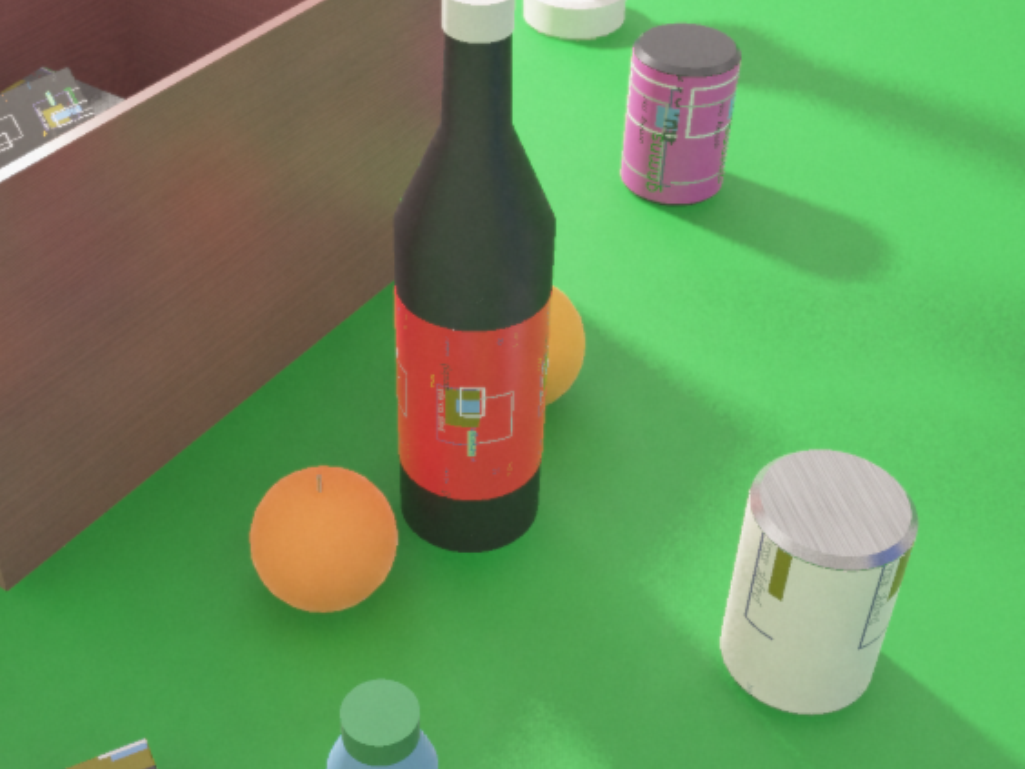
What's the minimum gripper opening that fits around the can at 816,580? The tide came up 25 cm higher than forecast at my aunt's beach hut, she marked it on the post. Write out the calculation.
Depth ~ 62.4 cm
Edges: (737, 558), (894, 605)
Size in the image = sqrt((894 - 737)**2 + (605 - 558)**2) = 164 px
Focal length ~ 1390 px
True size = depth * size in the image / focal length = 62.4 * 164 / 1390 = 7.4 cm
